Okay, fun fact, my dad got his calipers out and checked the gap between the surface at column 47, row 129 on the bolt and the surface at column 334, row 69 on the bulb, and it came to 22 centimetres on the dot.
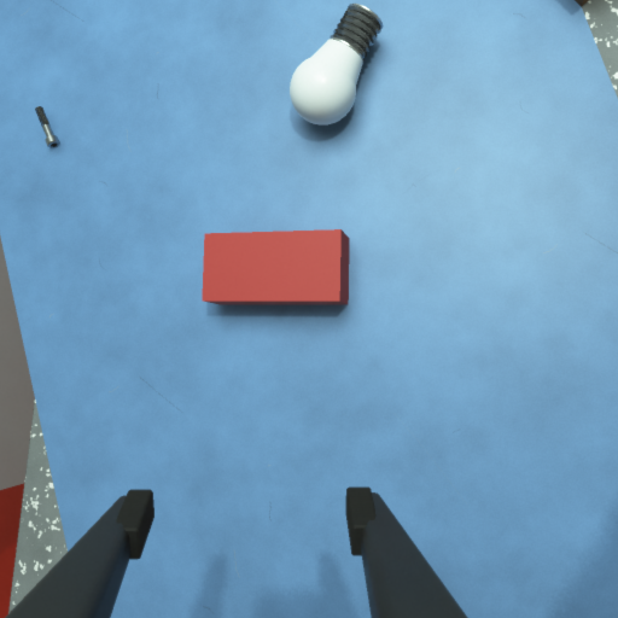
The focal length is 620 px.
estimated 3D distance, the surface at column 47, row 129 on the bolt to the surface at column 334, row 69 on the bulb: 22 centimetres
